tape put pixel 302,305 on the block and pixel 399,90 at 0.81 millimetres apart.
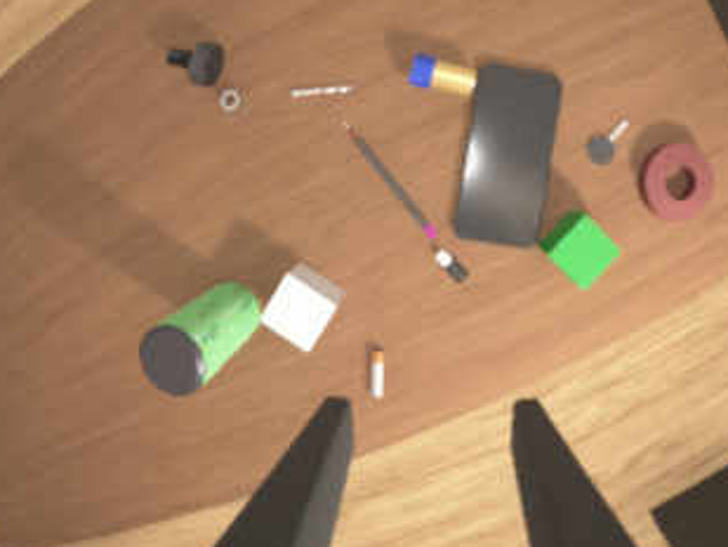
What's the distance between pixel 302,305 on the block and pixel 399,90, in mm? About 192 millimetres, going by the photo. Is 0.81 millimetres a typo?
